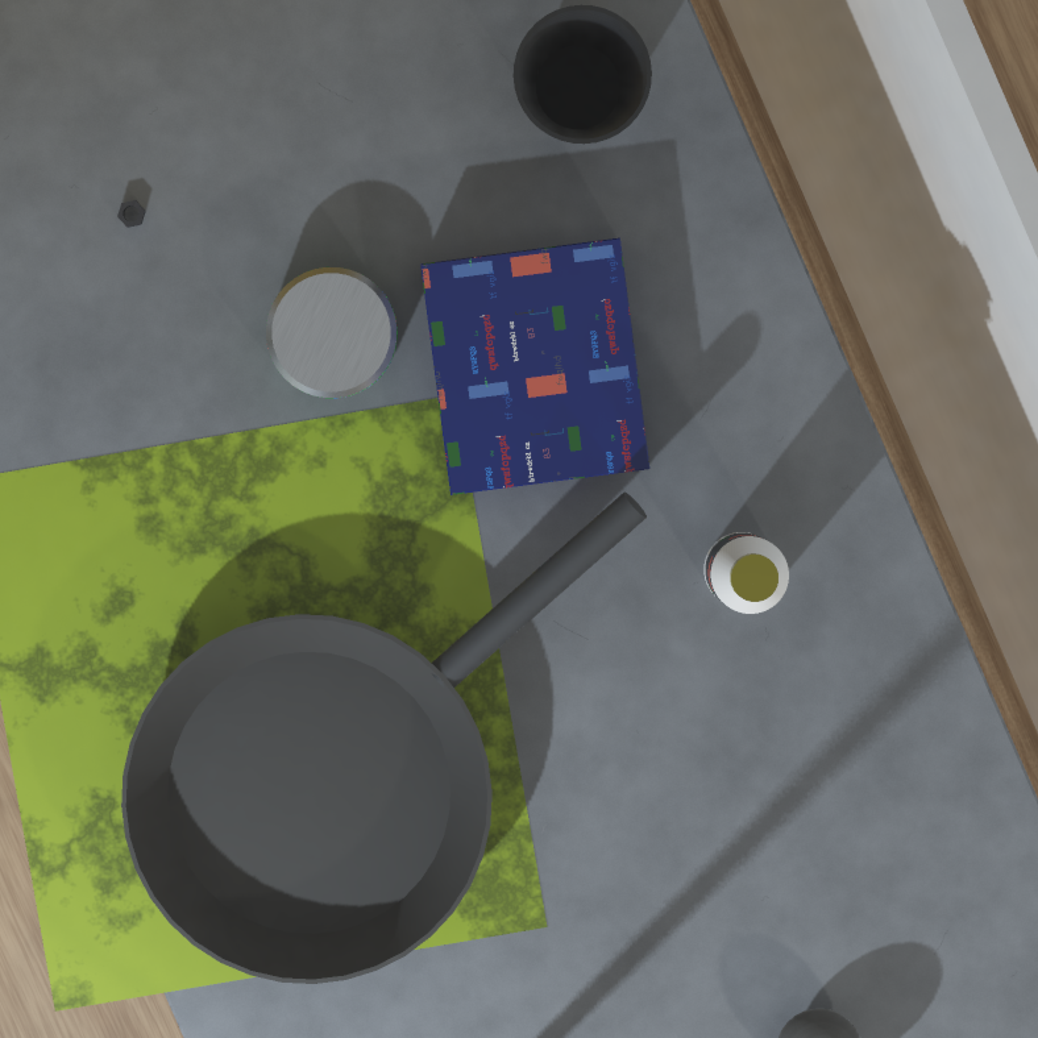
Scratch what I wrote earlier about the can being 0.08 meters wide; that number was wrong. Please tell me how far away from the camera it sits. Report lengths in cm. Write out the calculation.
Real size ≈ 8.4 cm
Opposite edges: (266, 332), (397, 332)
Apparent size = 397 − 266 = 131 px
Focal length ≈ 3880 px
Distance from the camera = focal length × real size / apparent size = 3880 × 8.4 / 131 = 248.8 cm
